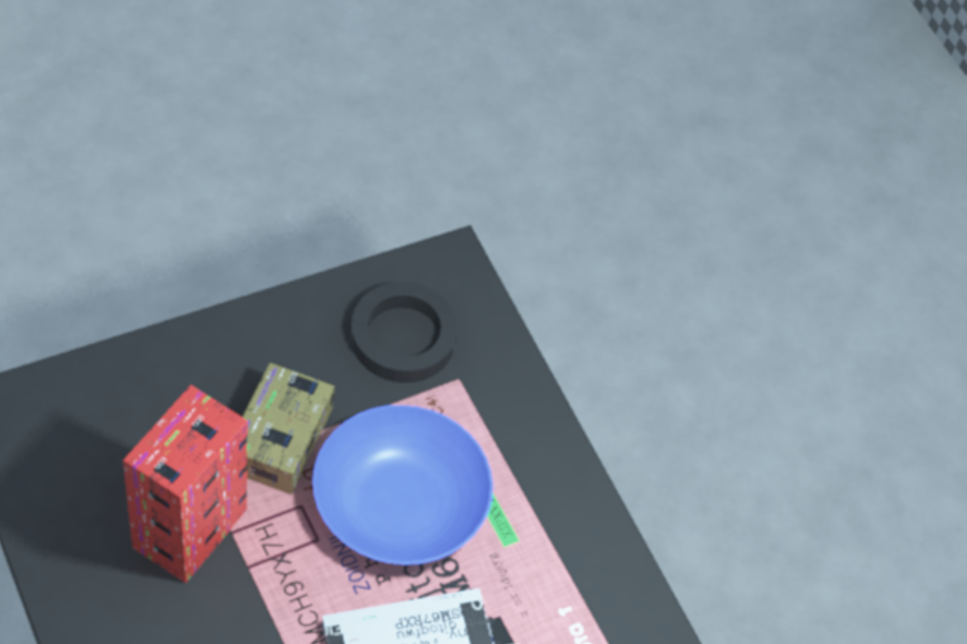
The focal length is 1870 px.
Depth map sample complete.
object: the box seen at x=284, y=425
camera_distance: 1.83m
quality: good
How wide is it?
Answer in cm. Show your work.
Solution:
Distance from the camera = 183.0 cm (from the question)
Opposite edges: (247, 411), (315, 443)
Size in pixels = √((315 - 247)² + (443 - 411)²) = 75 px
Actual size = distance from the camera · size in pixels / focal length = 183.0 · 75 / 1870 = 7.3 cm
